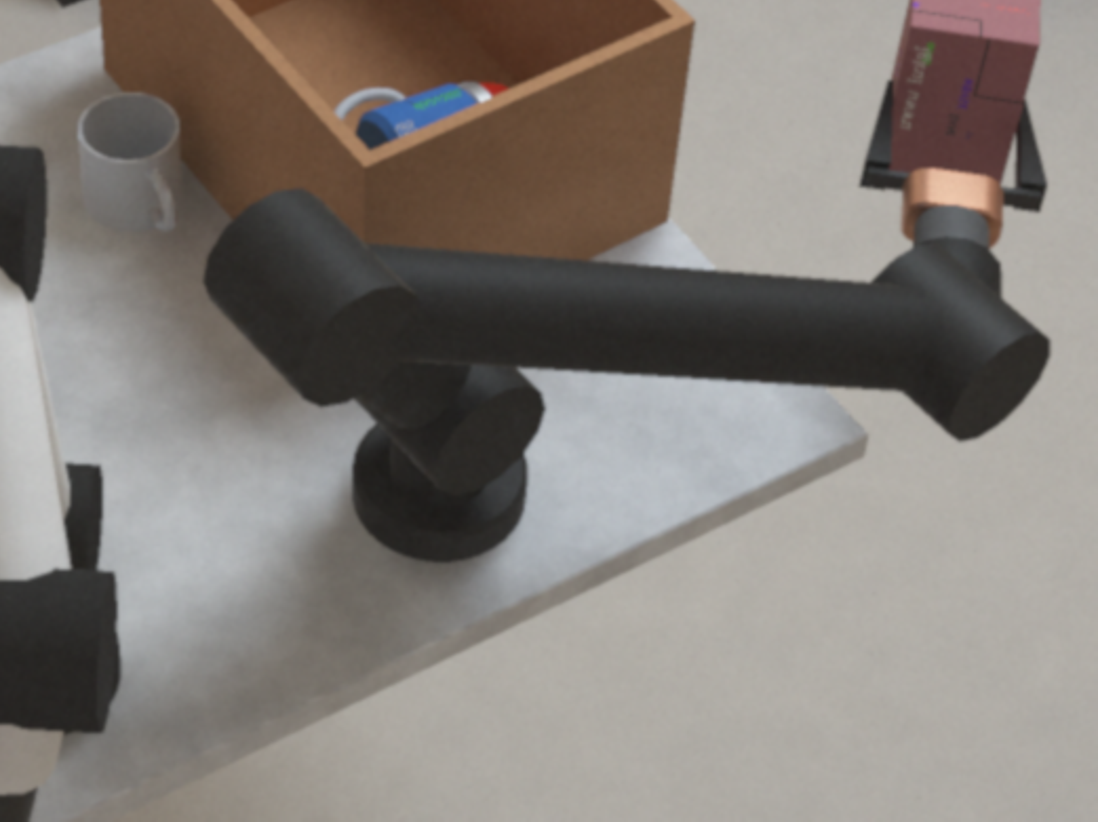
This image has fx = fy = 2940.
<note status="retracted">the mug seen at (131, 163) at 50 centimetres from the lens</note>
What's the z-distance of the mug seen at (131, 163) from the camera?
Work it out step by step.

True size ≈ 11.1 cm
Opposite edges: (129, 93), (129, 230)
Size in pixels = 230 − 93 = 137 px
Distance from the camera = focal length × true size / size in pixels = 2940 × 11.1 / 137 = 238.2 cm
